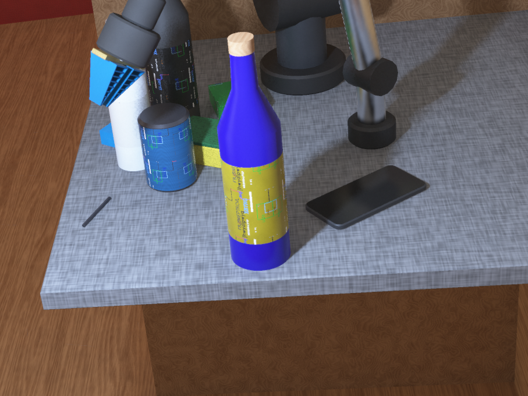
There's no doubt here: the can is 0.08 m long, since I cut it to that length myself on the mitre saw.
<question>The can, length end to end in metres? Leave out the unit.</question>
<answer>0.08</answer>
